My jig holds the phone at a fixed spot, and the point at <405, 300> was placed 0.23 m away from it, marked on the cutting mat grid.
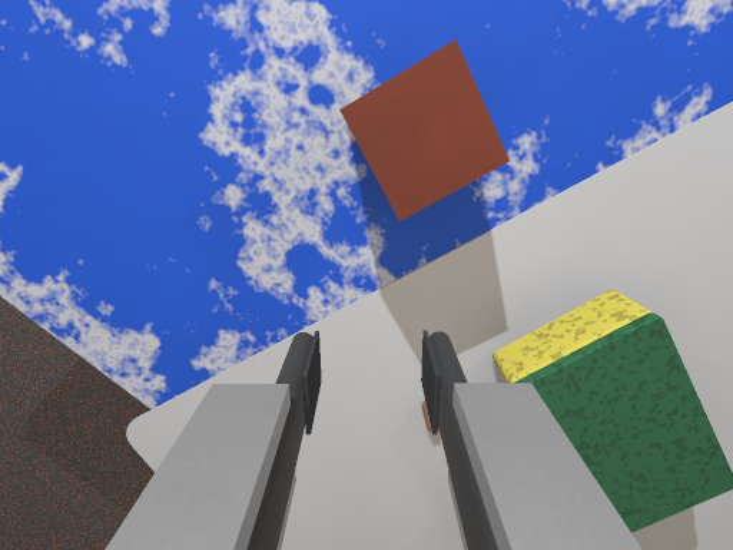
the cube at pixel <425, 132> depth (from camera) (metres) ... 0.159
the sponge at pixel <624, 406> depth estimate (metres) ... 0.204
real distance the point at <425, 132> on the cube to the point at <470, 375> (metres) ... 0.147
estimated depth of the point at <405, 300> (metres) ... 0.23
